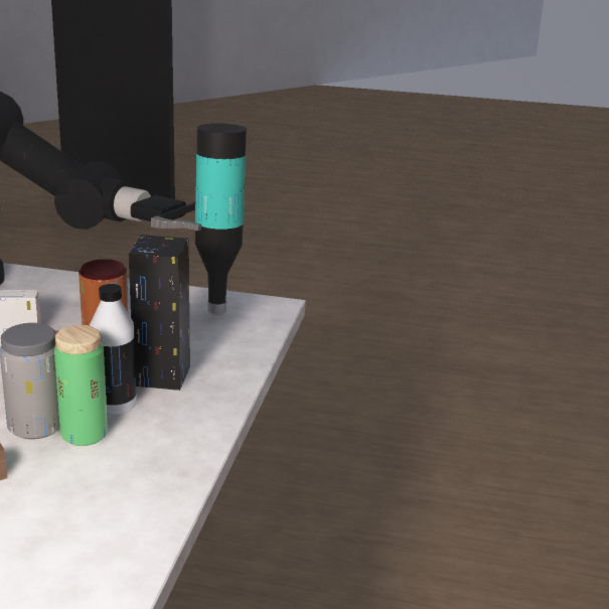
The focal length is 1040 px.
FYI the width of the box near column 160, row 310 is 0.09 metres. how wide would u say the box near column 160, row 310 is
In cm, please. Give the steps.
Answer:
Physical size ≈ 9.0 cm (as stated)
There's nothing to calculate: the width is 9.0 cm.
